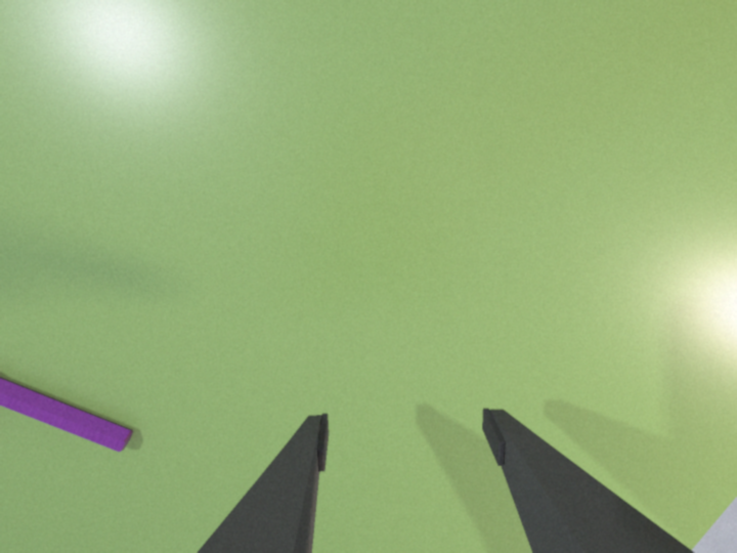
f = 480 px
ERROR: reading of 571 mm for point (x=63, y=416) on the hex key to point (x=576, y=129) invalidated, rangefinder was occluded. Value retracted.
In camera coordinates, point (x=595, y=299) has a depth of 185 mm.
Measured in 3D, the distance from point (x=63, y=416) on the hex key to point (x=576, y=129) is 215 mm.
